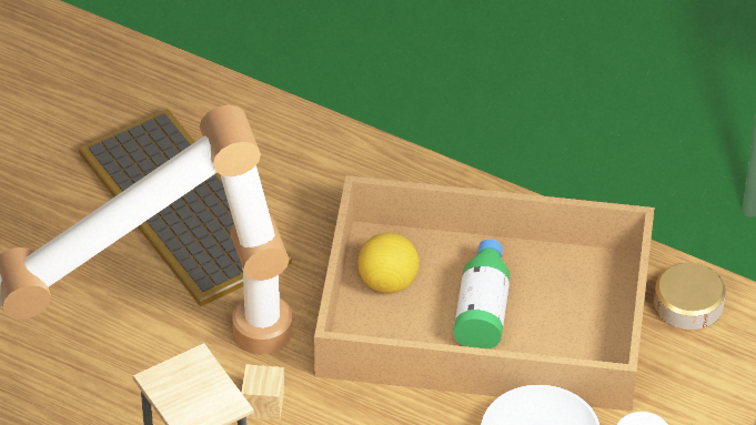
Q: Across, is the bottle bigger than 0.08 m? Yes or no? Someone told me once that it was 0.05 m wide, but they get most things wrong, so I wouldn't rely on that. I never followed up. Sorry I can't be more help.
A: no
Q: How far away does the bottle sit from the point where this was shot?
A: 3.75 m
